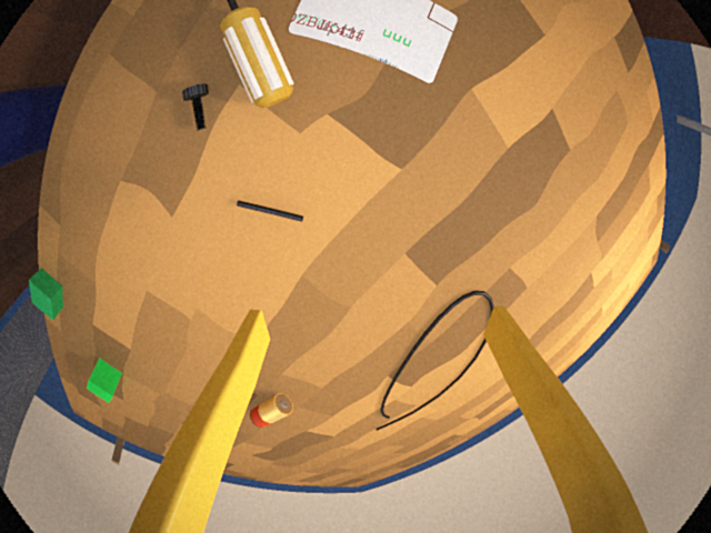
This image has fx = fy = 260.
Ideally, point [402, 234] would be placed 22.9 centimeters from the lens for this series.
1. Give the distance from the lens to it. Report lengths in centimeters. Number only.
17.3
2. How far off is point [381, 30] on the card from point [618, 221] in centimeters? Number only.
36
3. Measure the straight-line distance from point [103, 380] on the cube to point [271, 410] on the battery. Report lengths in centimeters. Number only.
20.9
